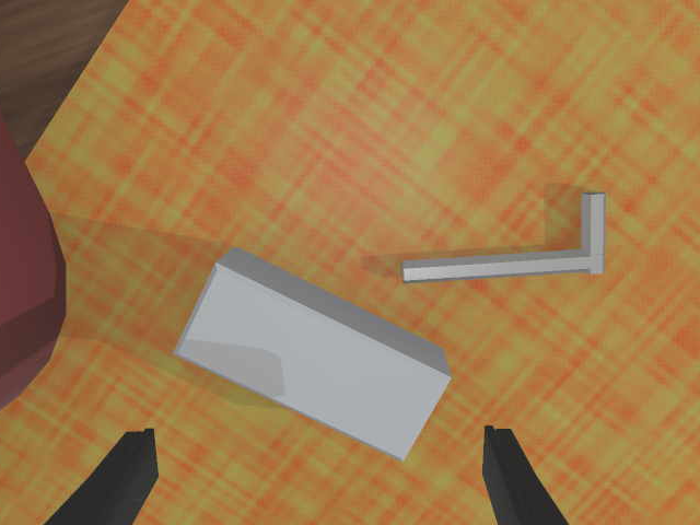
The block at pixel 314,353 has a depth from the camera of 0.152 m.
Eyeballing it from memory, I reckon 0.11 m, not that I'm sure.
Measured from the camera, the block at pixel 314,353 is 0.152 m away.
